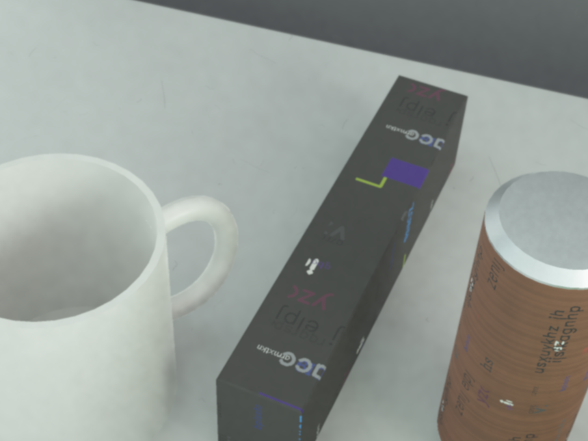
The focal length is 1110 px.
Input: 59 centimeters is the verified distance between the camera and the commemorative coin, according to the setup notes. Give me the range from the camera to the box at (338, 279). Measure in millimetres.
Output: 463
